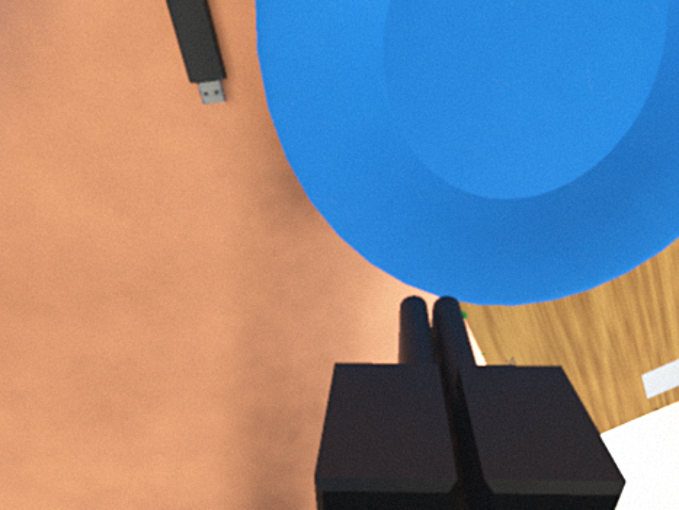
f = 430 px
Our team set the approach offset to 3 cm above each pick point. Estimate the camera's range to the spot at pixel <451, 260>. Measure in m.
It's about 0.166 m away.
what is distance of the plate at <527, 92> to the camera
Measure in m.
Roughly 0.155 m.
